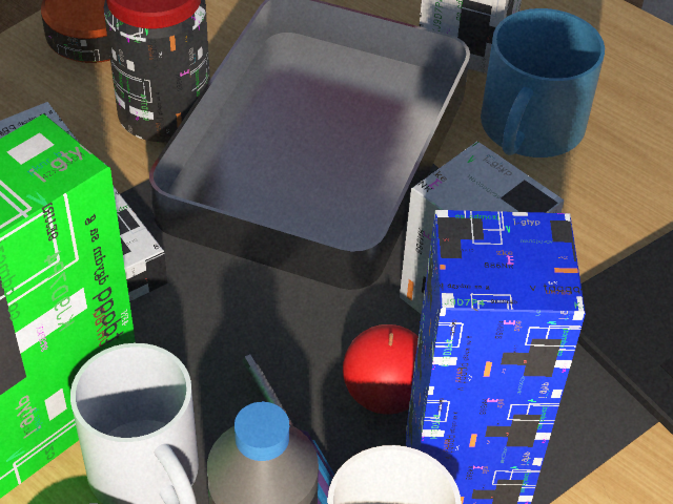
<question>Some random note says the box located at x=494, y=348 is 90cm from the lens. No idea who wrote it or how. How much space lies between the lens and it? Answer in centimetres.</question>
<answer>67.4cm.</answer>
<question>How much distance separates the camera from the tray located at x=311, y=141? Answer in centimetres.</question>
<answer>103.8cm.</answer>
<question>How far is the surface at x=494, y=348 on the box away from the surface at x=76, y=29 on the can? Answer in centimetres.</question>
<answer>55.3cm.</answer>
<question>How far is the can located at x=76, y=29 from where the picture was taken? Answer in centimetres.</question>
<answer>107.3cm.</answer>
